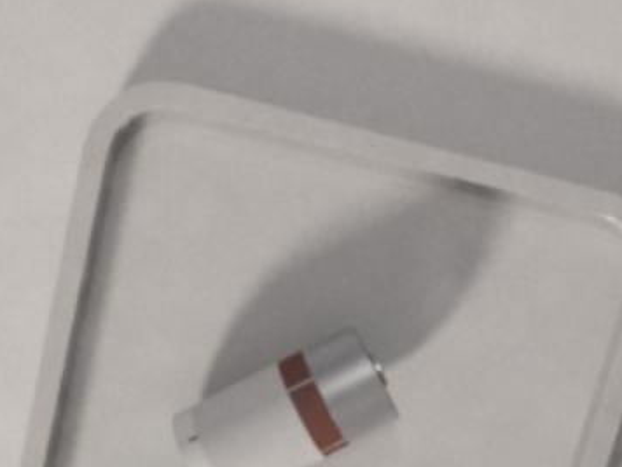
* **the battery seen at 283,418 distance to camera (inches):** 7.3
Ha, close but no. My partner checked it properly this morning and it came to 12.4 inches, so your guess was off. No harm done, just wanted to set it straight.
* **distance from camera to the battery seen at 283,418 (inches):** 12.4
